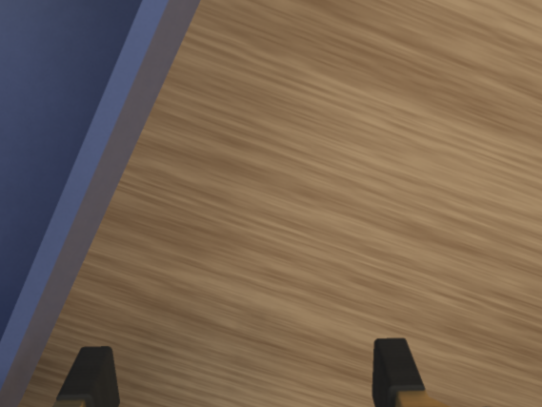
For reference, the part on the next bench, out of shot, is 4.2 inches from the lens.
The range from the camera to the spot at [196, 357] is 11.2 inches.
